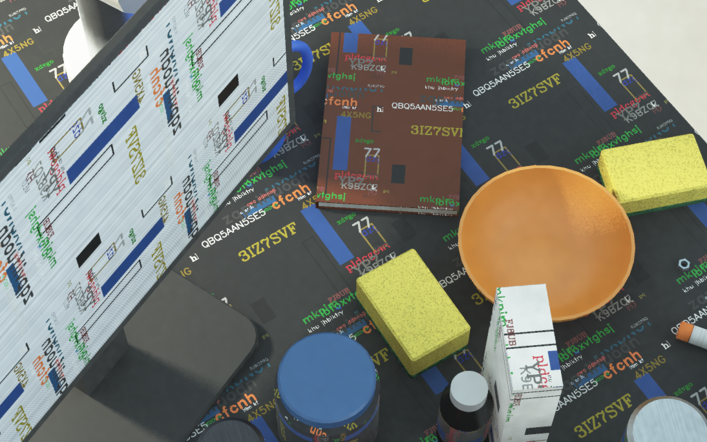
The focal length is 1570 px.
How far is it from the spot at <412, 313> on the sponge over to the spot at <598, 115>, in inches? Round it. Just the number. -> 12
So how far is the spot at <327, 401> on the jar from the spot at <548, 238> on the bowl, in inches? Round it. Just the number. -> 12
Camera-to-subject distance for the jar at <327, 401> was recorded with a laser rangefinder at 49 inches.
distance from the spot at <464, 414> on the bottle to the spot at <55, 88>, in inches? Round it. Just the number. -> 21
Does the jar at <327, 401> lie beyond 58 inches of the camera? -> no
